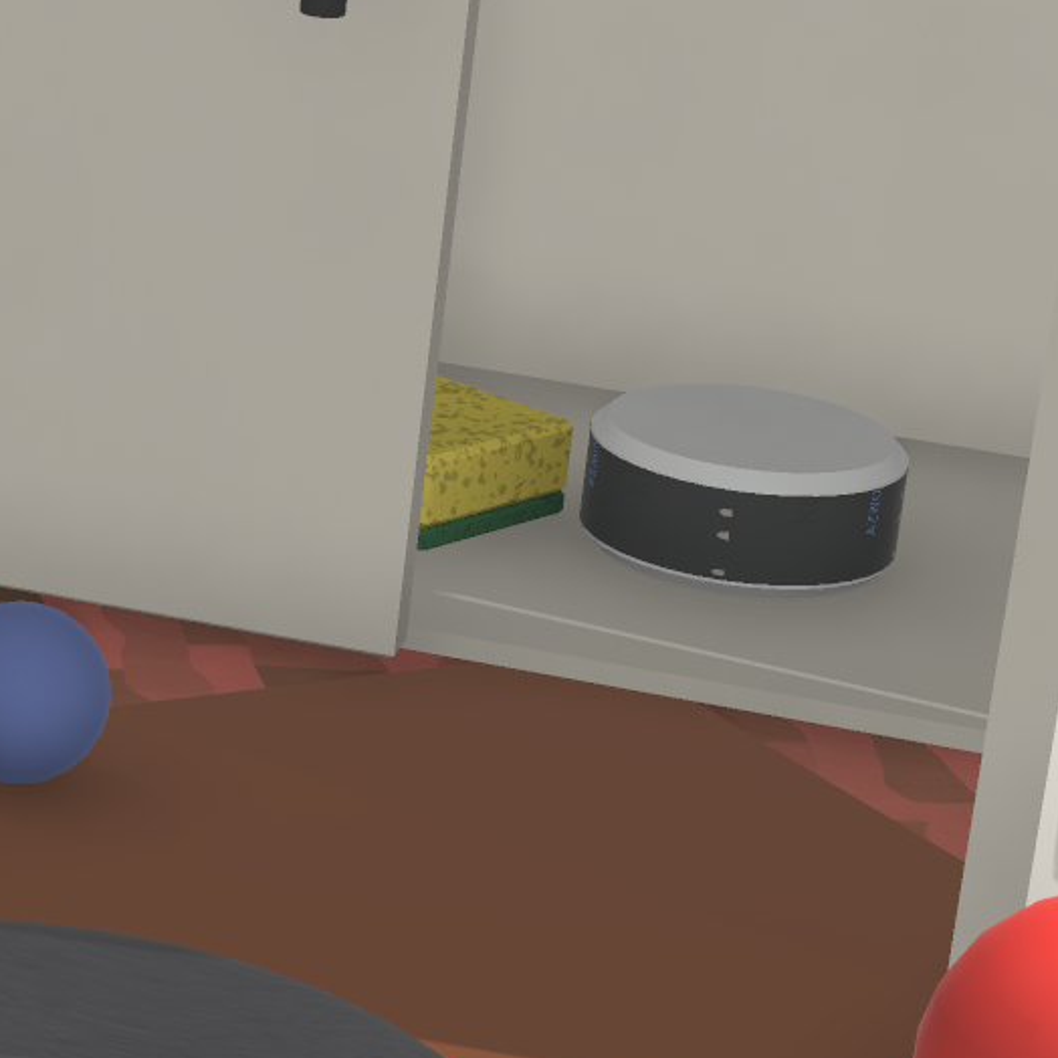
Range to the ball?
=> It's about 110 centimetres away.
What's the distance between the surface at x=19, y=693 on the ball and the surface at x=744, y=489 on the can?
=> Close to 25 centimetres.
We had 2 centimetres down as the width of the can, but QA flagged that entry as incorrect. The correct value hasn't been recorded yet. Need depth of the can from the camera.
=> Approximately 125 centimetres.
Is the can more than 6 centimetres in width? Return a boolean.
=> True
